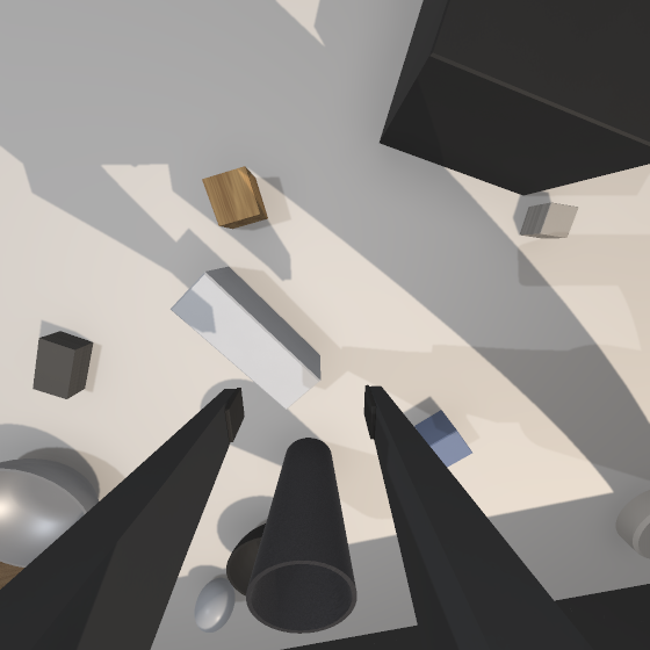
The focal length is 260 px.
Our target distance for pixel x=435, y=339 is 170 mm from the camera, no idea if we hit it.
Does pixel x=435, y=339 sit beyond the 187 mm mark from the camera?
Yes.

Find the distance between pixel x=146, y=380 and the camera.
238 mm.

